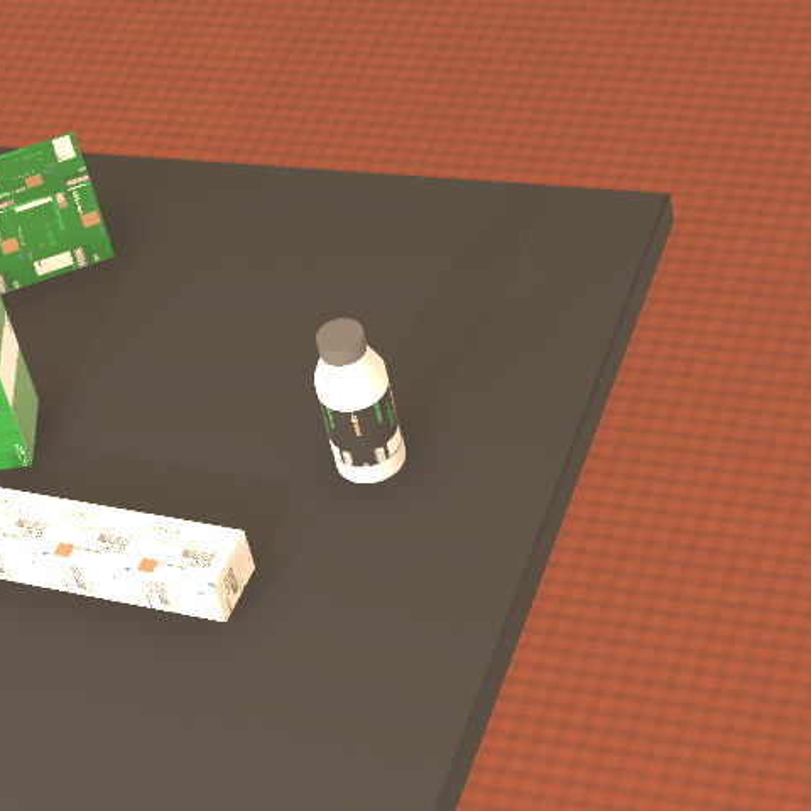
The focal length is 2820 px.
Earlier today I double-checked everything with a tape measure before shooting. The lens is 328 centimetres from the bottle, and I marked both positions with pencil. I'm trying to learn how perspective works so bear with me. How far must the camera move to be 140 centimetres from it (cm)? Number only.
188
